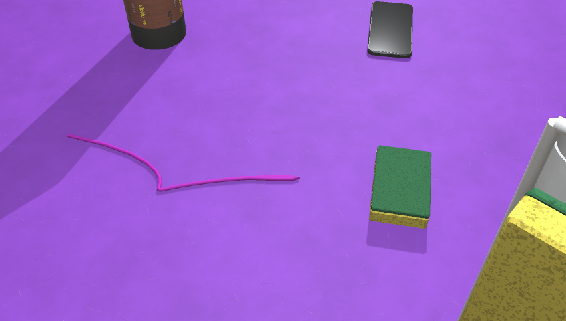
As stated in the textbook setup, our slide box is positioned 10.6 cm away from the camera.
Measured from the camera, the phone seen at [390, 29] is 96.2 cm away.
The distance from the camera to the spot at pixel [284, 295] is 64.5 cm.
